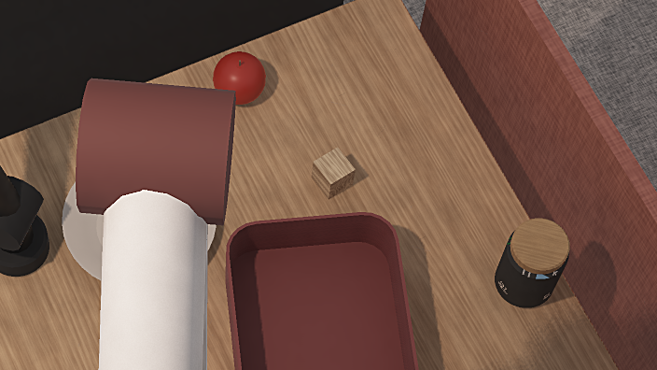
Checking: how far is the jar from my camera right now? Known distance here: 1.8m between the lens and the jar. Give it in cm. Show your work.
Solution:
Distance from the camera = 180.0 cm (given)
So the depth is 180.0 cm.
